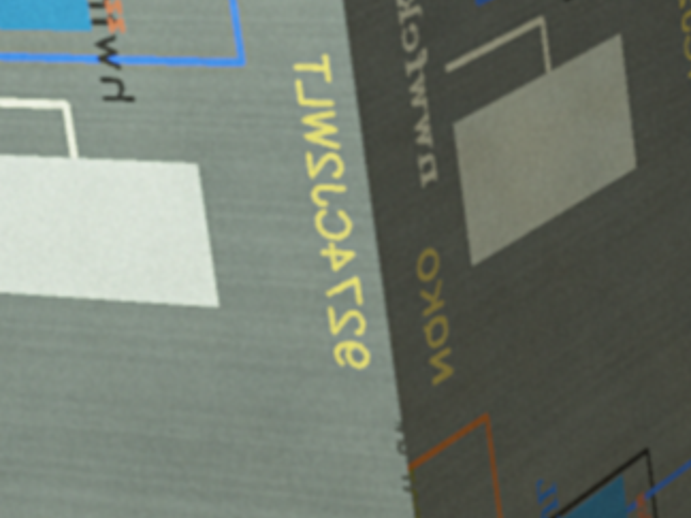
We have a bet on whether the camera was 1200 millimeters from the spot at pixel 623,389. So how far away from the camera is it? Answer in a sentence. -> The depth is 425 millimeters.
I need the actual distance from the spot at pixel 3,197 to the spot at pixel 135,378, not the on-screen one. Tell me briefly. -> Straight line: 24 millimeters.
